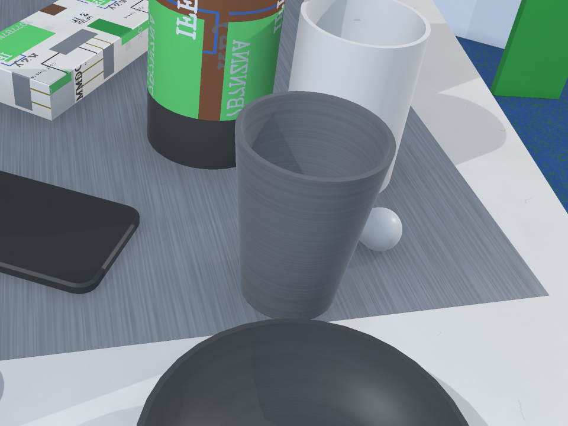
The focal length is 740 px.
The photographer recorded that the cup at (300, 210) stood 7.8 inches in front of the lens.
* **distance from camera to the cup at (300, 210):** 7.8 inches
